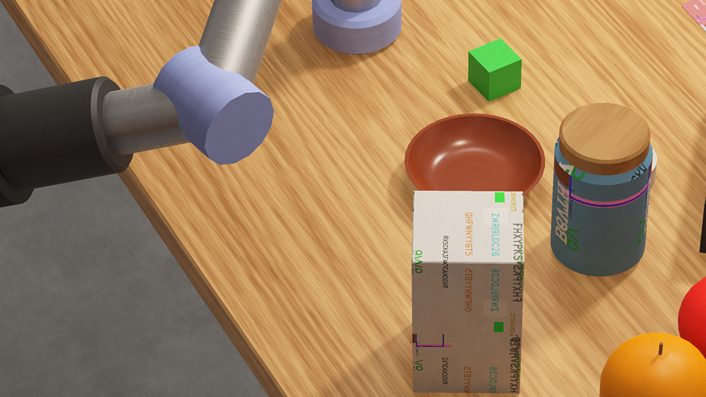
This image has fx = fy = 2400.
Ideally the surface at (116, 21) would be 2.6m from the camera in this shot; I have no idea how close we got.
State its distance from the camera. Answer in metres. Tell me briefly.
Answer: Depth: 2m.
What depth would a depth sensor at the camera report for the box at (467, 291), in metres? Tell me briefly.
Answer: About 1.62m from the camera.
